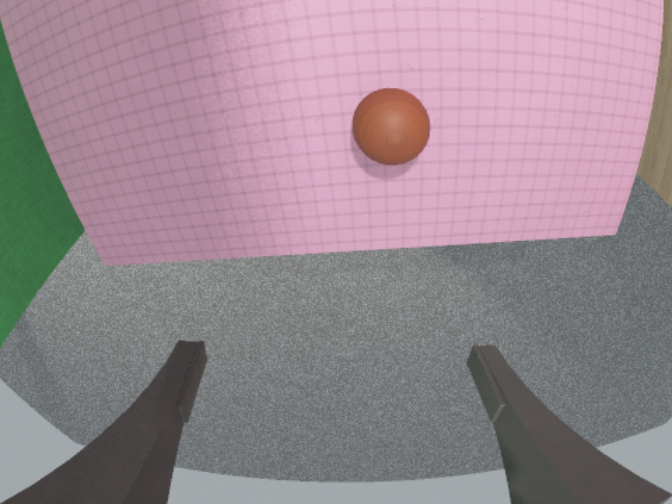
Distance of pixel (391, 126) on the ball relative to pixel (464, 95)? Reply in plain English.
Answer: The vector from pixel (391, 126) on the ball to pixel (464, 95) has a length of 9.8 cm.
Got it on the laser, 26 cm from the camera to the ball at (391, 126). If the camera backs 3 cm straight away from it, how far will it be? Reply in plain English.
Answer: That comes to 29 cm.
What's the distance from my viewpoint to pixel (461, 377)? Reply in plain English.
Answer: The distance between the lens and pixel (461, 377) is 227.6 cm.
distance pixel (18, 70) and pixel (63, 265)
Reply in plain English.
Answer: The 3D distance between pixel (18, 70) and pixel (63, 265) comes to 193.4 cm.
